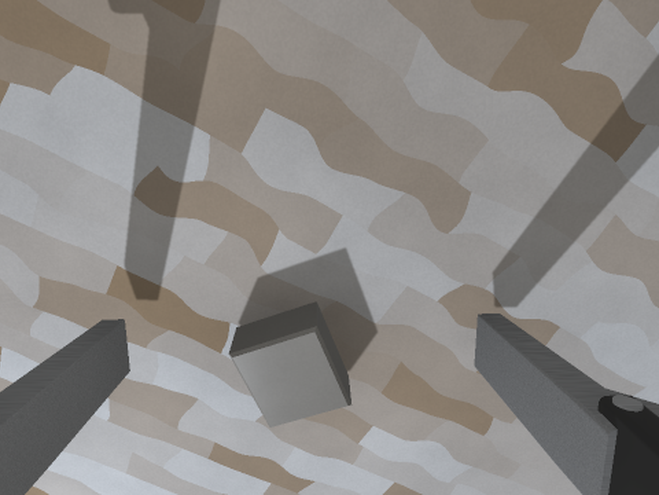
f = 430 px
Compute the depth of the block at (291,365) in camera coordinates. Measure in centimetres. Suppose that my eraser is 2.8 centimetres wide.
13.1 centimetres
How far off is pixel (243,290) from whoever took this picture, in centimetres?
13.9 centimetres
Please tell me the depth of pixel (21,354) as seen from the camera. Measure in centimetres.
14.6 centimetres
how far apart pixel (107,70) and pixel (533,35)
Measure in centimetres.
11.2 centimetres
